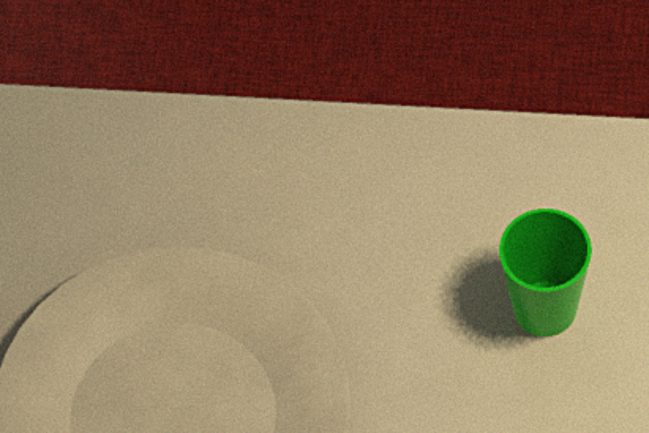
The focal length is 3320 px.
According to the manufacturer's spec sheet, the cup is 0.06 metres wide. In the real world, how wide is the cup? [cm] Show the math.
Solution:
True size = 6.0 cm (your figure)
There's nothing to calculate: the width is 6.0 cm.
